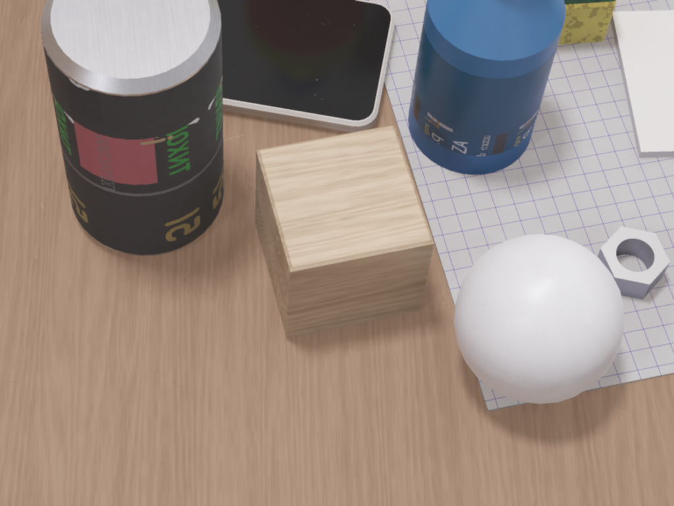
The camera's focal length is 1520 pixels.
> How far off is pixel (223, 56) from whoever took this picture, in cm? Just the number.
68.9
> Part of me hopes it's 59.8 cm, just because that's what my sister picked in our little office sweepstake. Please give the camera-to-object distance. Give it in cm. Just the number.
68.9
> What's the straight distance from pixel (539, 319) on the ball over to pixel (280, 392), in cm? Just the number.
11.4
